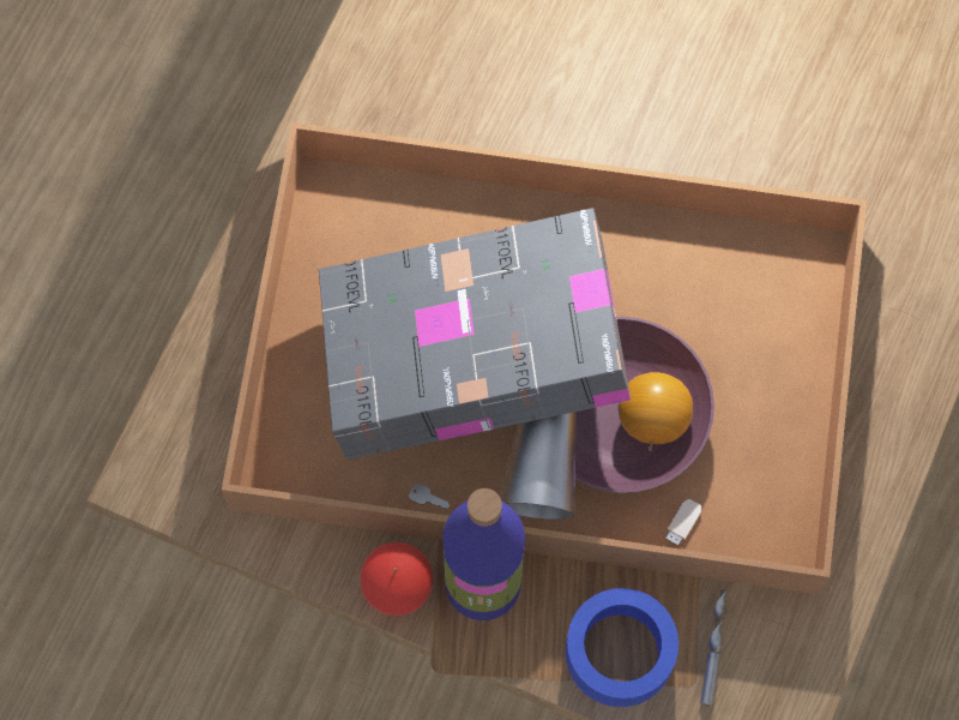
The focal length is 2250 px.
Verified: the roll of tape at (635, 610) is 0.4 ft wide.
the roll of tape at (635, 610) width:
0.4 ft
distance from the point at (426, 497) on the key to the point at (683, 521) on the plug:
1 ft
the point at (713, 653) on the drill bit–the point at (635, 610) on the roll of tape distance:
0.3 ft
